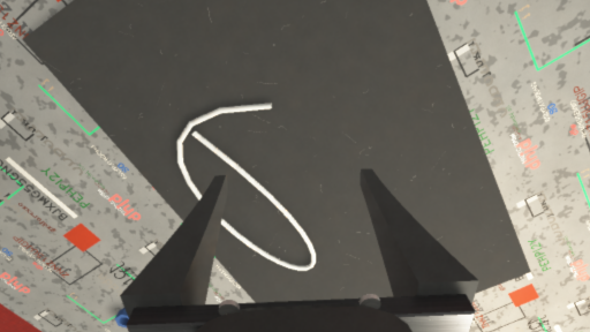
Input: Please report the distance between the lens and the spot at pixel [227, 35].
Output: around 24.9 cm
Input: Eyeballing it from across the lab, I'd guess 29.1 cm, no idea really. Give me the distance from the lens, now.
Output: around 24.9 cm
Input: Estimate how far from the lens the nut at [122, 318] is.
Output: around 38.2 cm
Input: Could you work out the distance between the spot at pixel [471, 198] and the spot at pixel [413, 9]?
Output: around 18 cm
